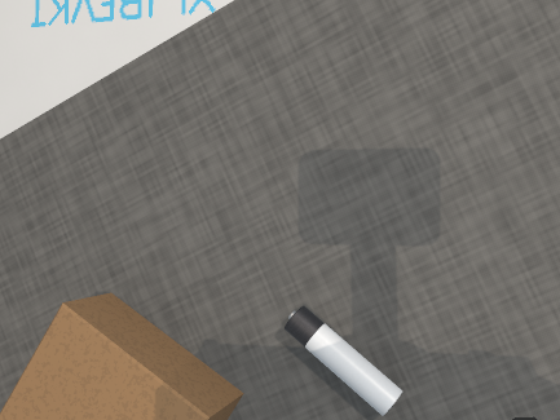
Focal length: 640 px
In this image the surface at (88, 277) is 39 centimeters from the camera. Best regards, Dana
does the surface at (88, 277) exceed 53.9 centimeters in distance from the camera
No
